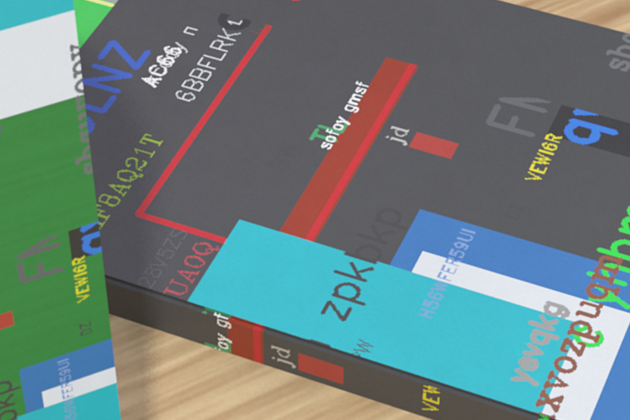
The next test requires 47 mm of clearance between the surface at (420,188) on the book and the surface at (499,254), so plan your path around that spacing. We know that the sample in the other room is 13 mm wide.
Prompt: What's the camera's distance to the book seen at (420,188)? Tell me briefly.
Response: 423 mm.

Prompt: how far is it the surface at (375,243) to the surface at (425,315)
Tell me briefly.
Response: About 23 mm.

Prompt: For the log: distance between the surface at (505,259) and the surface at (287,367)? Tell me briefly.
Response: Looks like 52 mm.

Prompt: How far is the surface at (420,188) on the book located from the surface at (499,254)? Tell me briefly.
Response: About 26 mm apart.

